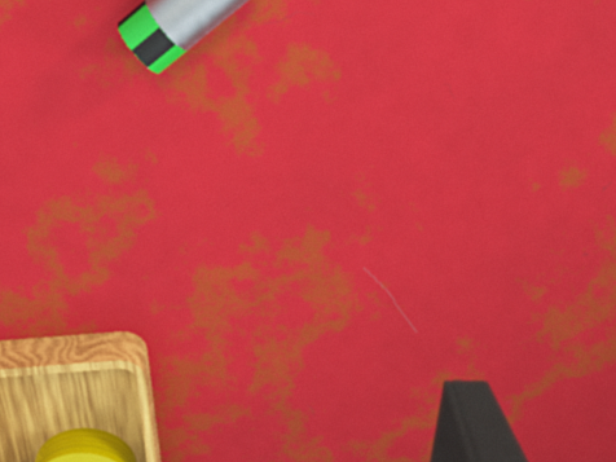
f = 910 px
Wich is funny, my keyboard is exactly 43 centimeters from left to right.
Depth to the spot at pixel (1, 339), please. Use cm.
44.2 centimetres.

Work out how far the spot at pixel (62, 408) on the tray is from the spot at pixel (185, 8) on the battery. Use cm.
22.7 centimetres.

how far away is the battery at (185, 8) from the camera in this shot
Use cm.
34.8 centimetres.

